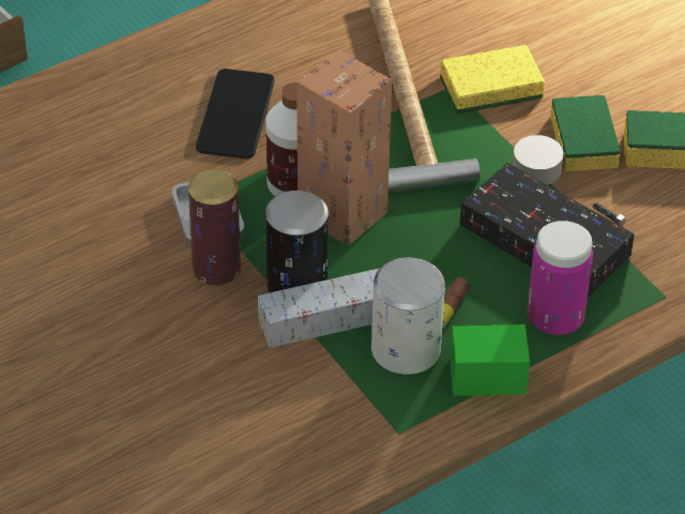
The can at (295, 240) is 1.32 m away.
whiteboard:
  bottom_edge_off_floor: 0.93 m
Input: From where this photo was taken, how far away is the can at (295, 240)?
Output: 1.32 m.
